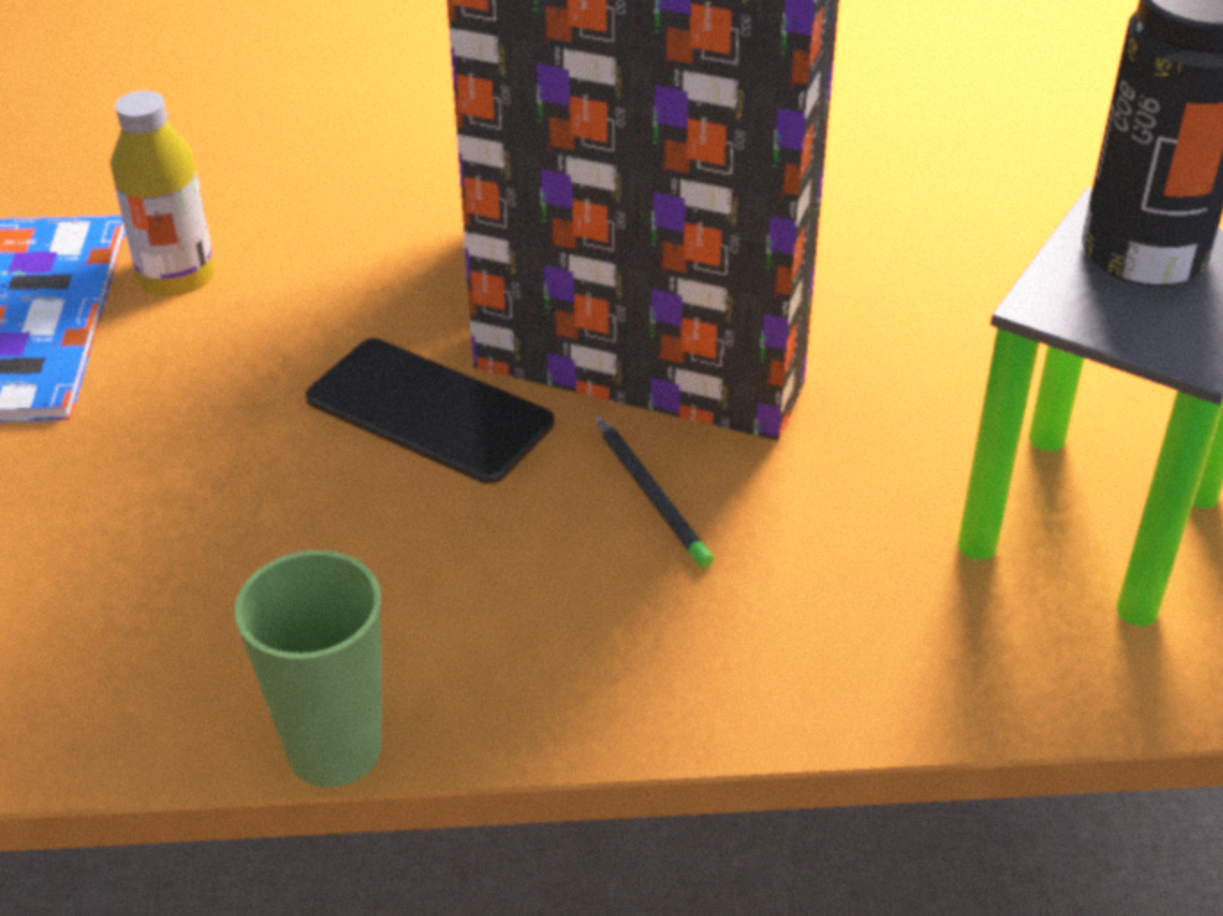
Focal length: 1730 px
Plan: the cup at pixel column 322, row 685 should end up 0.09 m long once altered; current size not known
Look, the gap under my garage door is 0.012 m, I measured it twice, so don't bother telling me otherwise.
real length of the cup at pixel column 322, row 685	0.12 m
